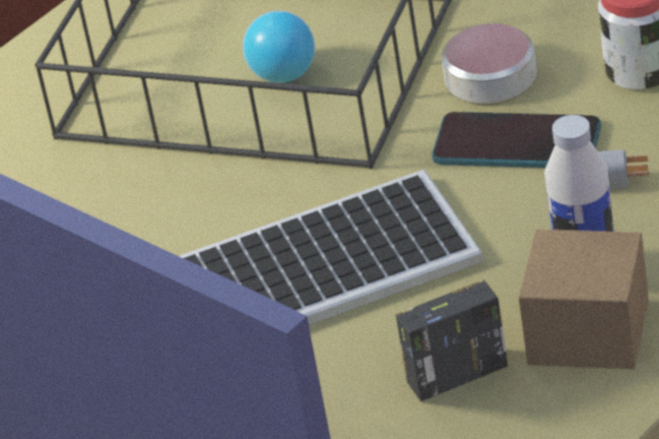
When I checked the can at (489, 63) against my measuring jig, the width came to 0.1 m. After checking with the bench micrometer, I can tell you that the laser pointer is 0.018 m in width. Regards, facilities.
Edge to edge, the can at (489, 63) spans 0.1 m.
